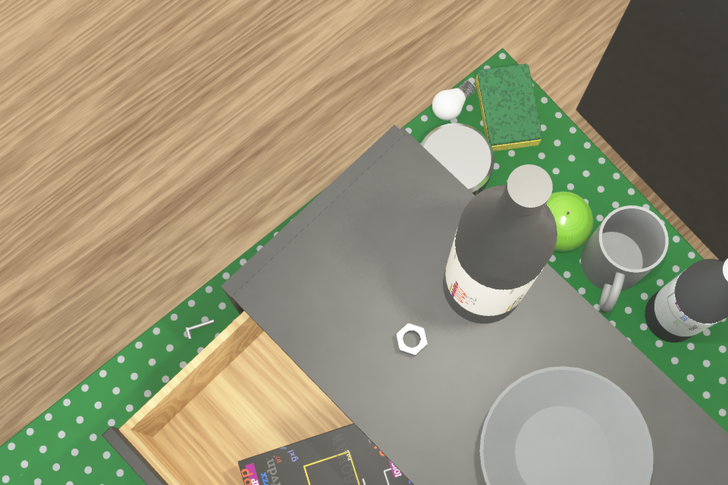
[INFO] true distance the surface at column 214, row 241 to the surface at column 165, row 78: 33.8 cm.
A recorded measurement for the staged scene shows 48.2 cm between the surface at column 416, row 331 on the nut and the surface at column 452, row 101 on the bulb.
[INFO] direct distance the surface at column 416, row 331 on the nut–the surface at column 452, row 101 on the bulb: 48.2 cm.
